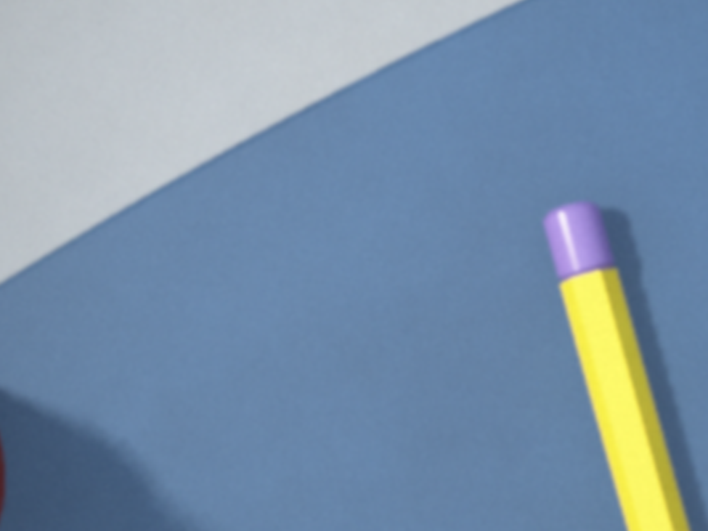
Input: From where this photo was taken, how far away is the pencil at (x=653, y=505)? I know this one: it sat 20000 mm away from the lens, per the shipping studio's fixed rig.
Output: It looks closer to 162 mm, so I'd double-check that 20000 mm.
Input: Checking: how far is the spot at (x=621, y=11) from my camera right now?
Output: 179 mm.
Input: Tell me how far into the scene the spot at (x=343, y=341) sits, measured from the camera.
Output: 190 mm.
